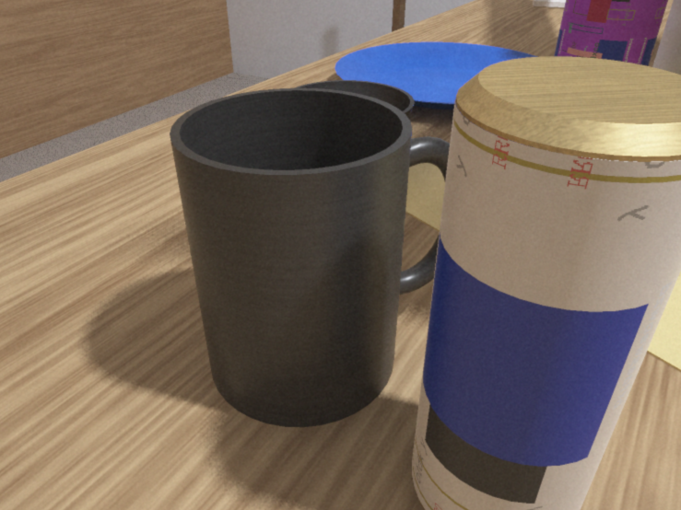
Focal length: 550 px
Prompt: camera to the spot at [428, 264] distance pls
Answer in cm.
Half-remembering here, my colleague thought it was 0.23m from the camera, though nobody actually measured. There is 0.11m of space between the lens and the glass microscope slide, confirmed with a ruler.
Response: Roughly 23.5cm

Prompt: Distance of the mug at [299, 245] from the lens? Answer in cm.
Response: Roughly 15.9cm

